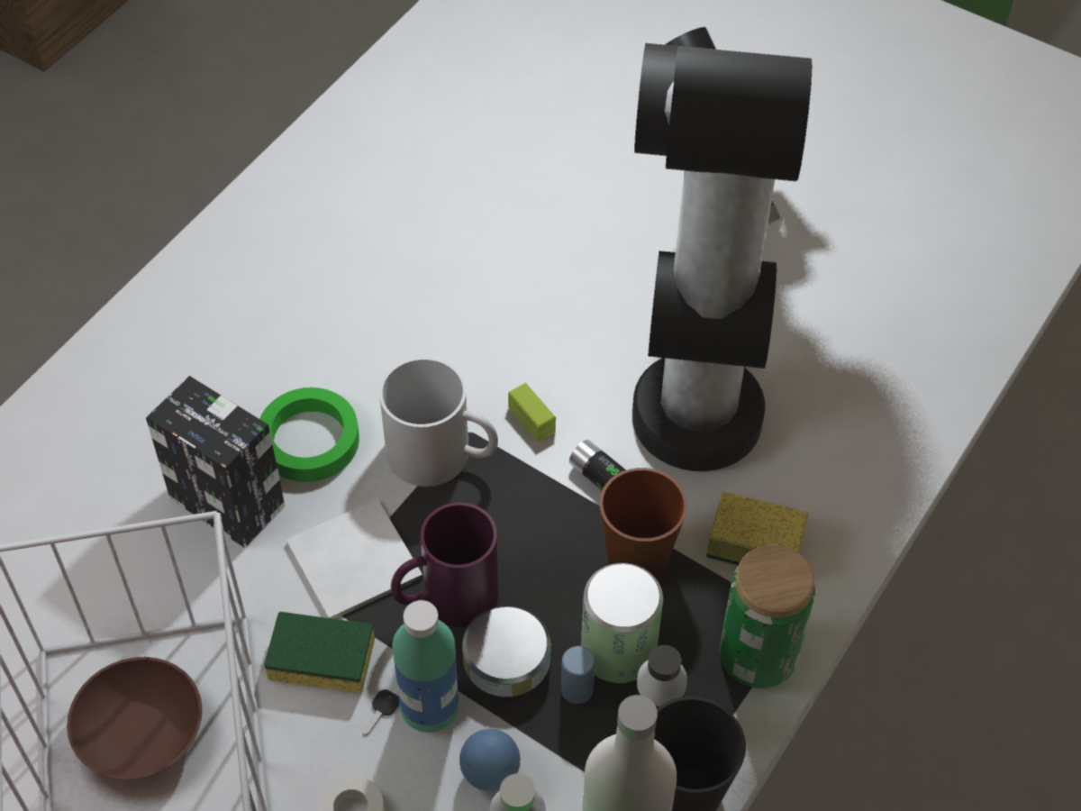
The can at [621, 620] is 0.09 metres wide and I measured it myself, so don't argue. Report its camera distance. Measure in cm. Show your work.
True size = 9.0 cm (your figure)
Edges: (582, 621), (659, 625)
Apparent size = sqrt((659 - 582)**2 + (625 - 621)**2) = 77 px
Focal length ~ 1760 px
Distance = focal length * true size / apparent size = 1760 * 9.0 / 77 = 205.7 cm
